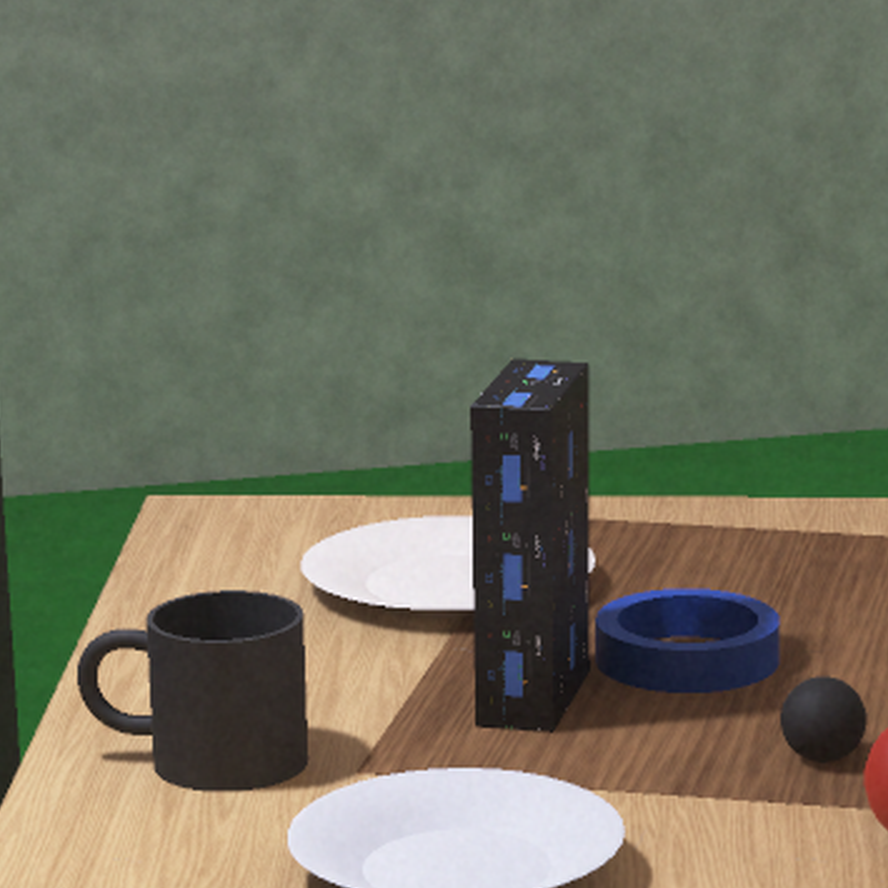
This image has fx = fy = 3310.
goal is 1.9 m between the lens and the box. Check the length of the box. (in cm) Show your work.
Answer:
Distance ≈ 168.7 cm
Edges: (530, 361), (530, 729)
Span in the image = 729 - 361 = 368 px
Physical span = distance * span in the image / focal length = 168.7 * 368 / 3310 = 18.8 cm
